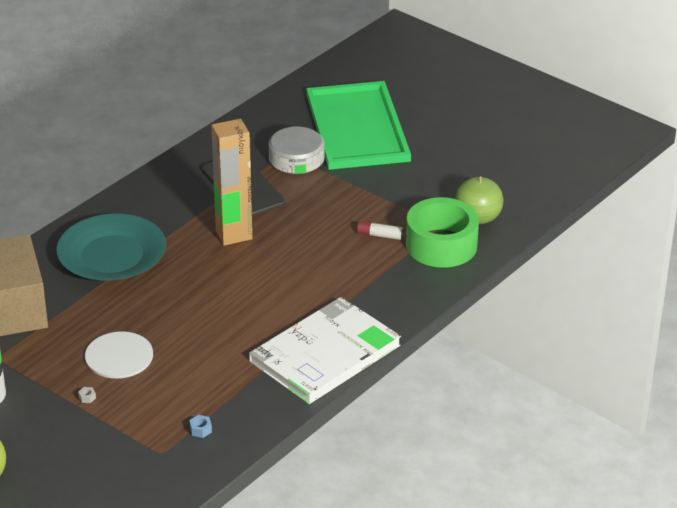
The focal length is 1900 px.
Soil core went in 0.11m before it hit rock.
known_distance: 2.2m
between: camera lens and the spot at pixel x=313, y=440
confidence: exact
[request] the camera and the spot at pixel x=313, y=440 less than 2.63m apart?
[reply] Yes.
